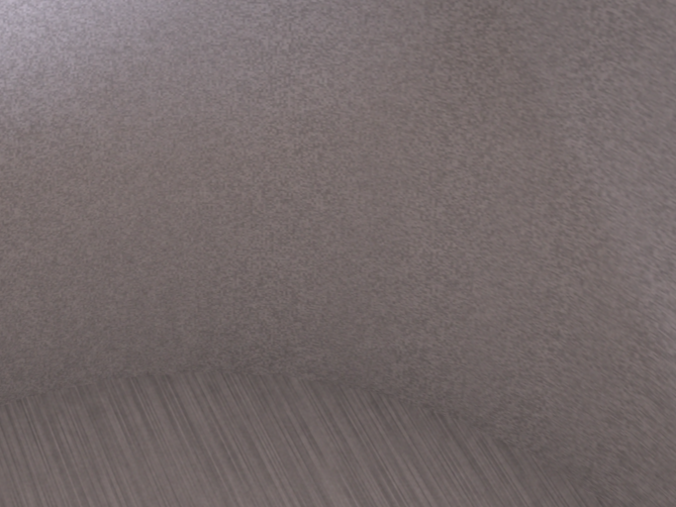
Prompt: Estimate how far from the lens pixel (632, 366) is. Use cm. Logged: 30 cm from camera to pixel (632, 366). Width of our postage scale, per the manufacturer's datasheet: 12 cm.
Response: 30 centimeters

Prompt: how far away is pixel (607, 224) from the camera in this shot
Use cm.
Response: 28.7 centimeters

